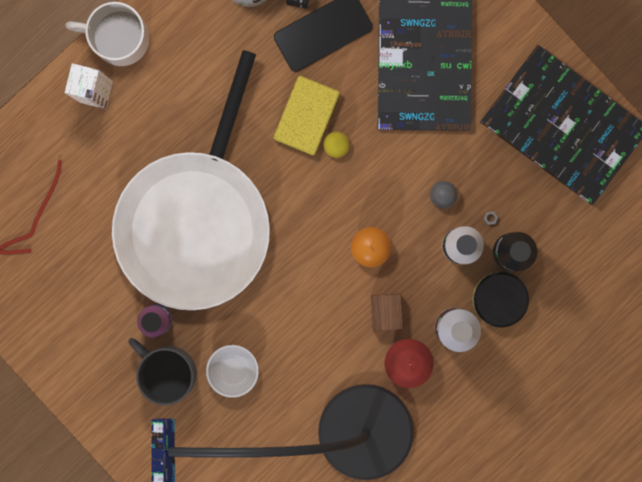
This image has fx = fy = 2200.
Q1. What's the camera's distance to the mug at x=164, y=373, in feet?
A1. 11.1

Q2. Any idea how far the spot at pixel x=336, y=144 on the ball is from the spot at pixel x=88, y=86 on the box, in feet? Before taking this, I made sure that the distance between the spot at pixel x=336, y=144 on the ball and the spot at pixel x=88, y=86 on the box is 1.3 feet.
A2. 1.3

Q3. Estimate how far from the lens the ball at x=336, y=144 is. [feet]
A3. 10.8

